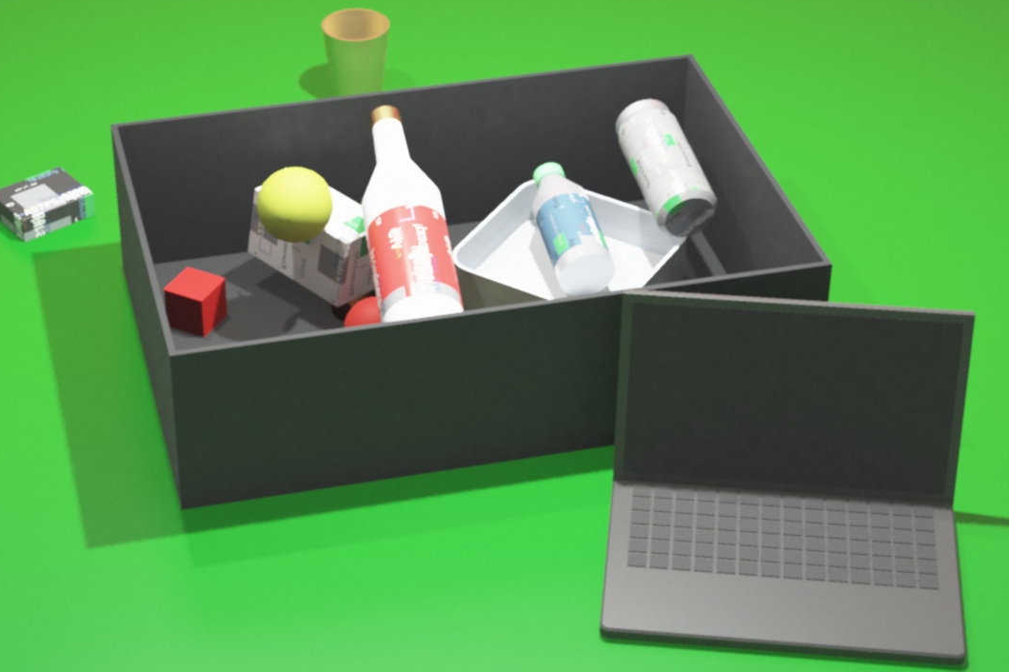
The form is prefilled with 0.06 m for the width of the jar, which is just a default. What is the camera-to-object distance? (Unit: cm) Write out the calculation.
True span ≈ 6.1 cm
Edges: (637, 182), (693, 154)
Apparent span = √((693 - 637)² + (182 - 154)²) = 63 px
Focal length ≈ 2480 px
Distance from the camera = focal length × true span / apparent span = 2480 × 6.1 / 63 = 240.1 cm
